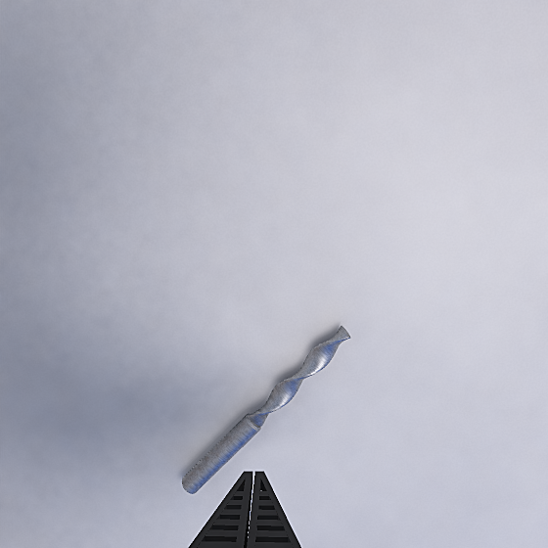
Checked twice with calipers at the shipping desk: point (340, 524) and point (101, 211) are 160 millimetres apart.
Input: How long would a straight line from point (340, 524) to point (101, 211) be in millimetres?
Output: 160
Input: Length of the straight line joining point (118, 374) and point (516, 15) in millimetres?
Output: 186
